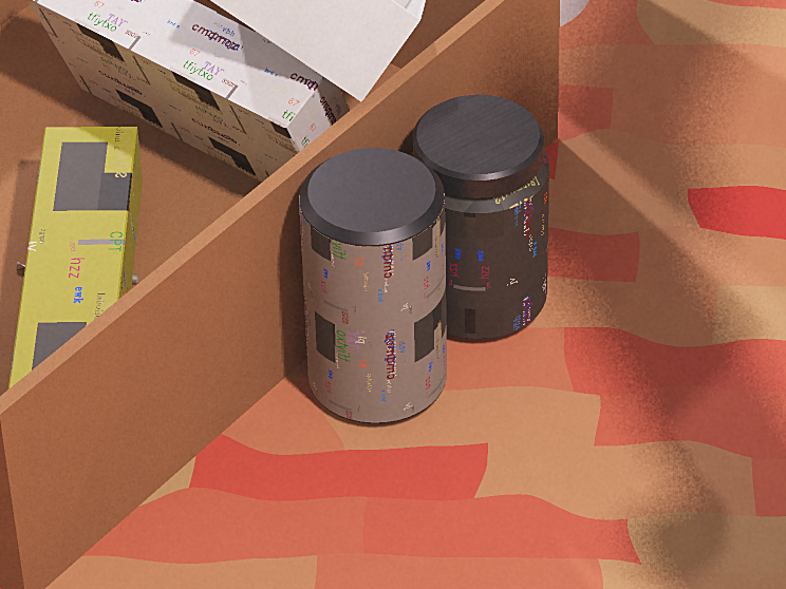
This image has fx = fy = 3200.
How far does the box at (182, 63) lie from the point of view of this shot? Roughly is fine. 1.6 m or so.
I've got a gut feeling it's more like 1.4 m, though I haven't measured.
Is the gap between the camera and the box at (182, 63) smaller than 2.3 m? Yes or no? yes
